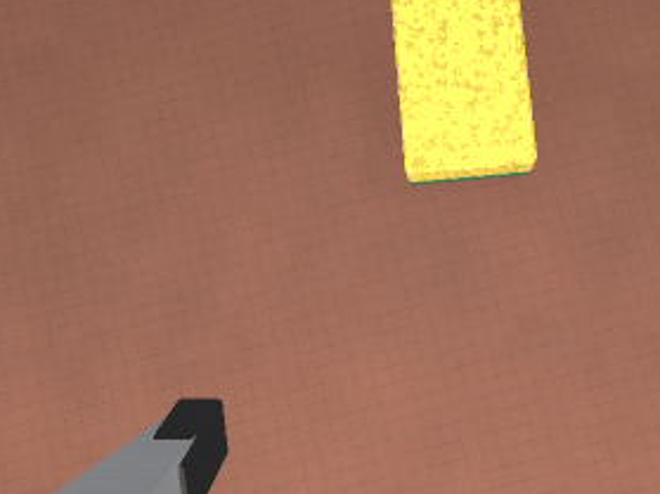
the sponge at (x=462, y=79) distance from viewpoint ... 38.2 centimeters
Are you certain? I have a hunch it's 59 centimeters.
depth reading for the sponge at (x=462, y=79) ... 38.2 centimeters
